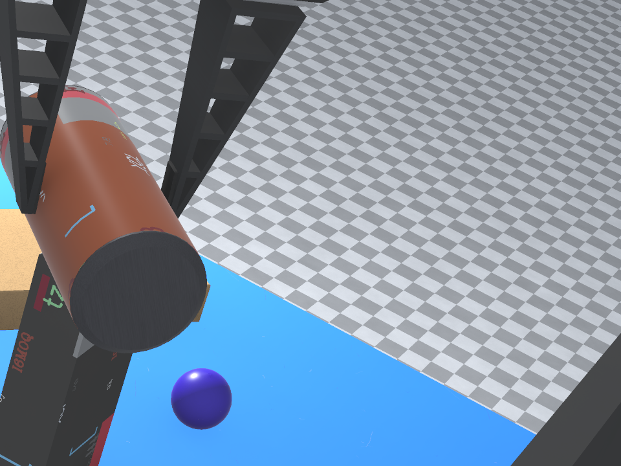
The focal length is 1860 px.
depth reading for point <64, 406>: 103 cm.
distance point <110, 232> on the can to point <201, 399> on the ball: 52 cm.
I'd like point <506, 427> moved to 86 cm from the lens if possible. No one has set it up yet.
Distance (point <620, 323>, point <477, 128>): 66 cm.
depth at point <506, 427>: 133 cm.
